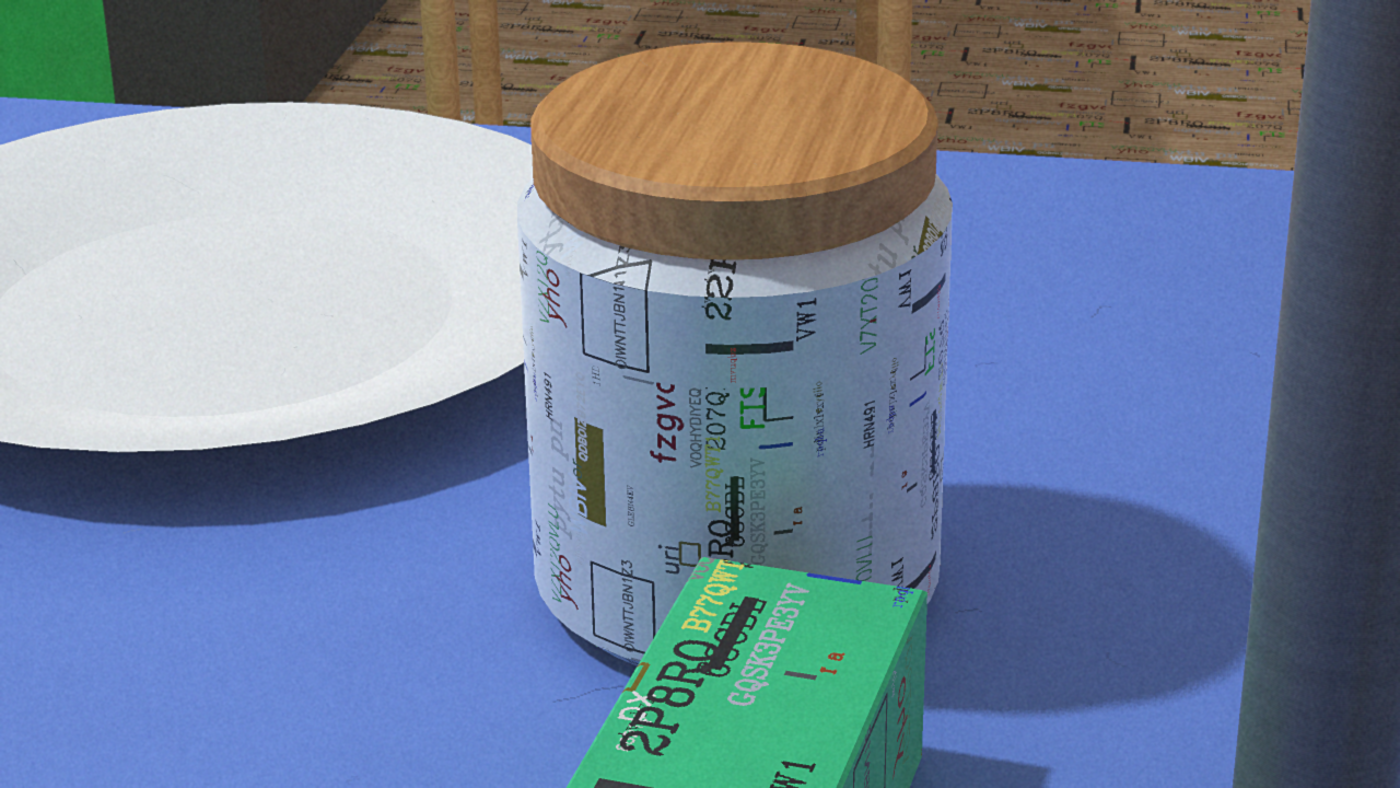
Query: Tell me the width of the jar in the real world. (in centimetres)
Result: ~8.5 cm
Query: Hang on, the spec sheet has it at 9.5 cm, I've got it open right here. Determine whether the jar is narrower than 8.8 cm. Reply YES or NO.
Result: NO
